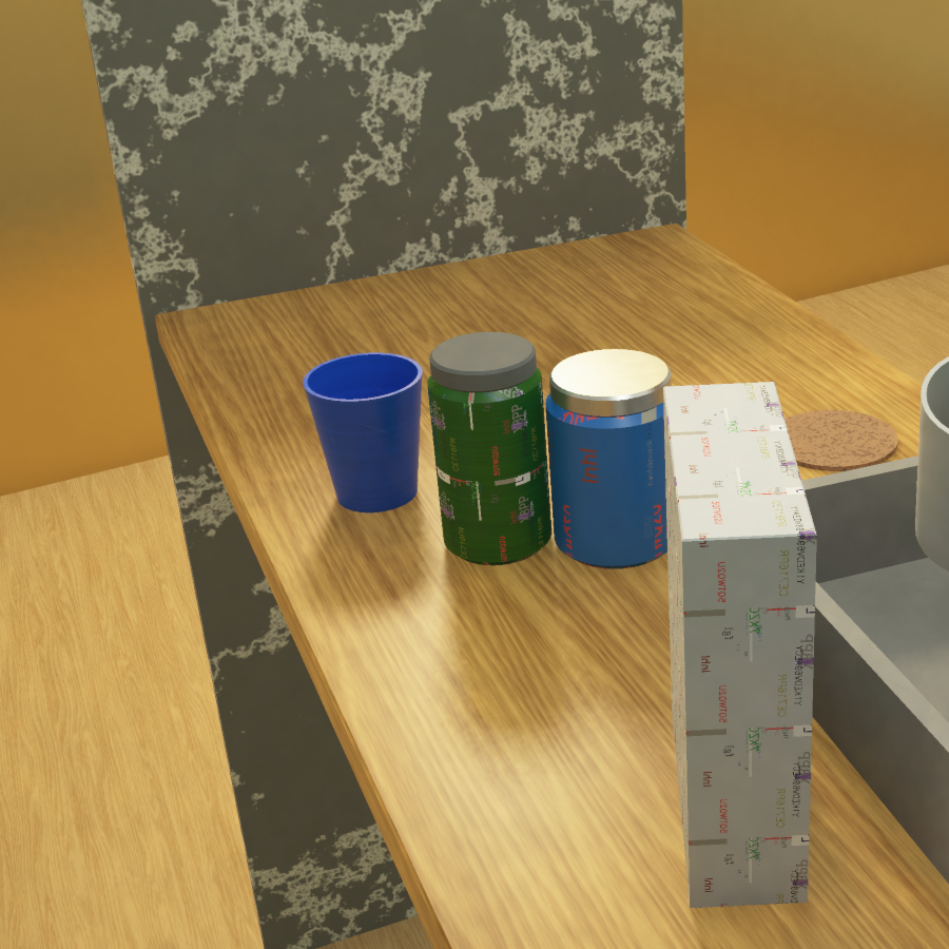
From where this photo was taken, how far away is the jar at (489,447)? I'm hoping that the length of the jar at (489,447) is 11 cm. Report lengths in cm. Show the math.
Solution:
True size ≈ 15.6 cm
Opposite edges: (481, 332), (497, 564)
Size in pixels = √((497 - 481)² + (564 - 332)²) = 233 px
Focal length ≈ 1550 px
Depth = focal length × true size / size in pixels = 1550 × 15.6 / 233 = 103.8 cm
